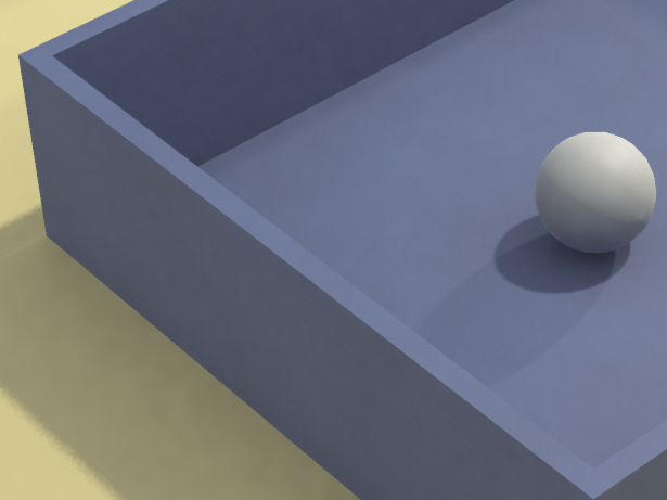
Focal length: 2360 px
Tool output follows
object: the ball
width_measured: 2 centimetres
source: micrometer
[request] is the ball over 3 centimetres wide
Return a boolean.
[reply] False
